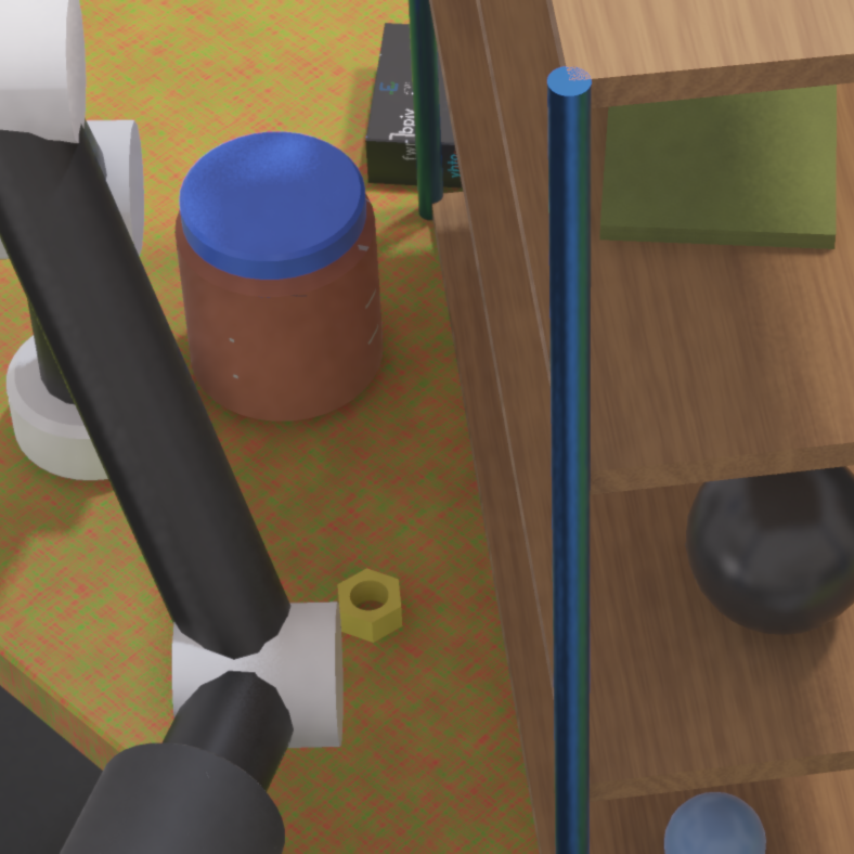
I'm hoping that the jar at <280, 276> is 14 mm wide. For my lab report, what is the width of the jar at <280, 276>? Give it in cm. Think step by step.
Depth ≈ 148.2 cm
Opposite edges: (182, 288), (377, 264)
Size in the image = √((377 − 182)² + (288 − 264)²) = 196 px
Focal length ≈ 3440 px
True size = depth × size in the image / focal length = 148.2 × 196 / 3440 = 8.4 cm
